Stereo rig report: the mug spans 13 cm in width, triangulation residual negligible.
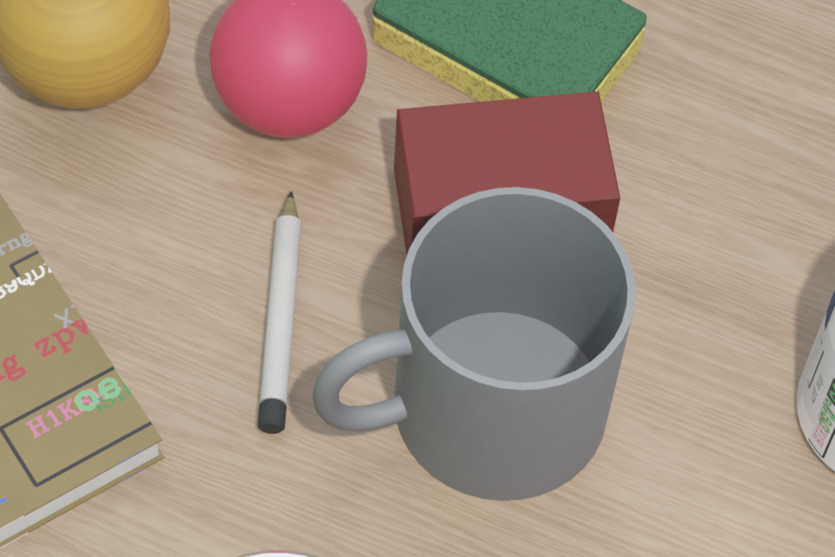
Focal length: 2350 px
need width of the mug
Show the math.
Real size = 13.0 cm, as given
No estimate is needed, so the answer is 13.0 cm.
